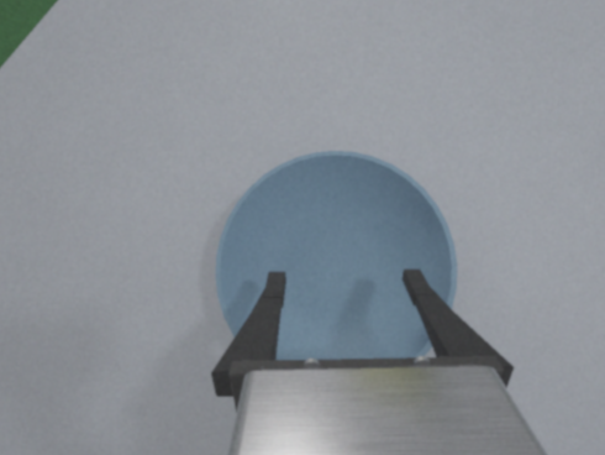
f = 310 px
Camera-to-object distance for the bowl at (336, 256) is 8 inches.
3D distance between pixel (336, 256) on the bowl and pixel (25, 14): 71 inches
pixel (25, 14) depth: 51 inches
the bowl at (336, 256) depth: 8 inches
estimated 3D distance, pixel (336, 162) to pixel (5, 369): 11 inches
